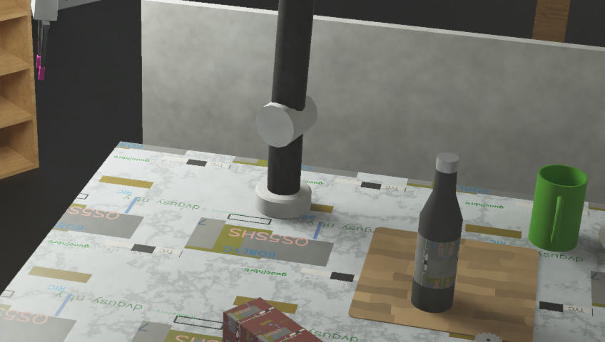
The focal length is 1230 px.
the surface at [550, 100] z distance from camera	7.1ft
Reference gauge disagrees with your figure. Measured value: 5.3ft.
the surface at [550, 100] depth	5.3ft
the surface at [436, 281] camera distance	4.2ft
